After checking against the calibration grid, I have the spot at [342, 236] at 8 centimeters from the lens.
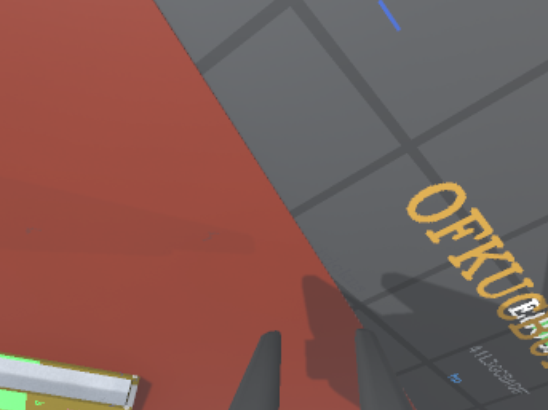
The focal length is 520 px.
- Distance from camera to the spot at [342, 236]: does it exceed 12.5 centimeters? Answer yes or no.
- no
